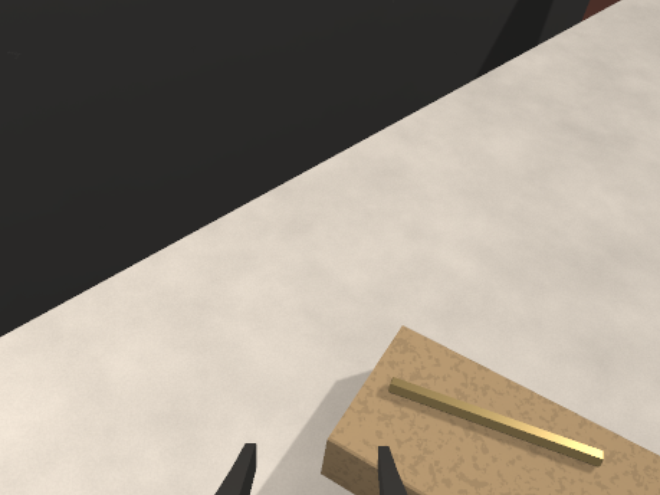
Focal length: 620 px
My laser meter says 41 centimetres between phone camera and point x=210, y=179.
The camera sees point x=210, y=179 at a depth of 41 centimetres.
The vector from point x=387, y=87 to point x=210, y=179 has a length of 18 centimetres.
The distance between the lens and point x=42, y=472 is 19 centimetres.
